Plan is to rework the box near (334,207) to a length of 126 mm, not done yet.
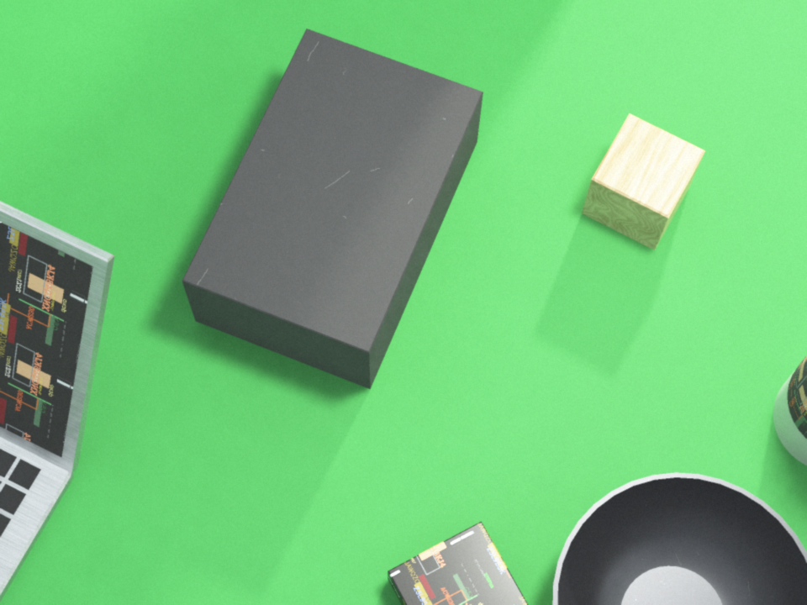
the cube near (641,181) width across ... 61 mm
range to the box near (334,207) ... 1021 mm
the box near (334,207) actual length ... 220 mm
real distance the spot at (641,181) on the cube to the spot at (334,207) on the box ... 214 mm
